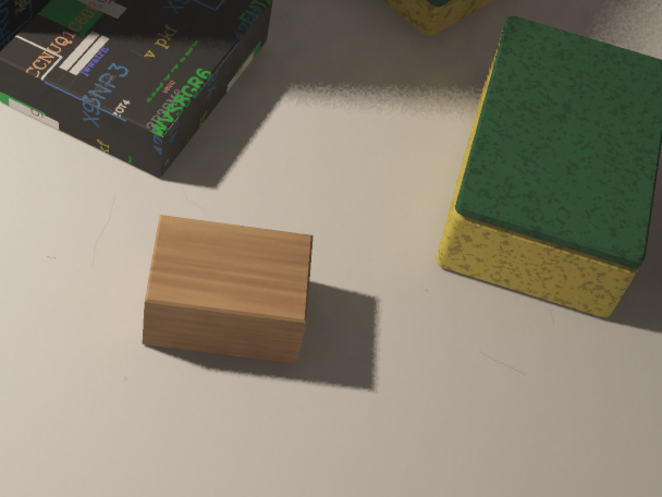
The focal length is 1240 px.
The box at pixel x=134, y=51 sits 20 inches from the camera.
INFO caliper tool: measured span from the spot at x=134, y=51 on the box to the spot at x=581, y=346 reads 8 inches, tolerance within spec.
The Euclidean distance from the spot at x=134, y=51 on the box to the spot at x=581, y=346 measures 8 inches.
